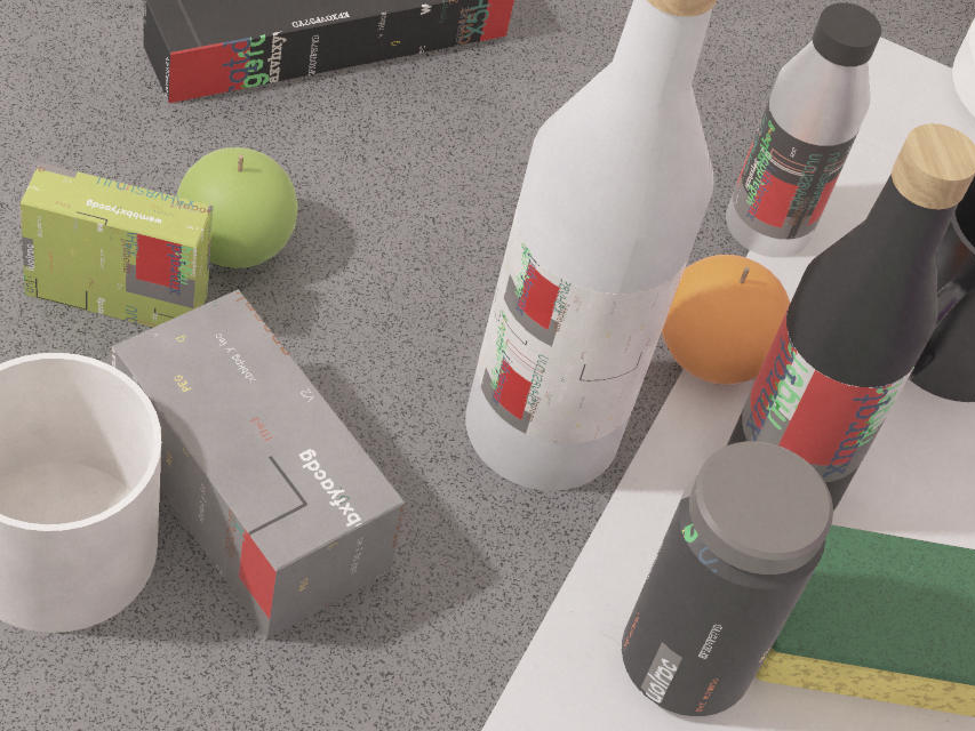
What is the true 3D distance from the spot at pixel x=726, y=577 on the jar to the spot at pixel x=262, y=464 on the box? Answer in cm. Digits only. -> 20.7
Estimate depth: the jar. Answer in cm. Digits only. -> 77.1
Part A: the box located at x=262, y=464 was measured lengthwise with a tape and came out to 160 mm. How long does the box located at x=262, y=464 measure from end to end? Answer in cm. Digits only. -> 16
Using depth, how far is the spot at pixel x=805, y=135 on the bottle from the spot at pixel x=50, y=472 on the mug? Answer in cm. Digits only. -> 43.3
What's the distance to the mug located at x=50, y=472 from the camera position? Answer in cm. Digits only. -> 97.6
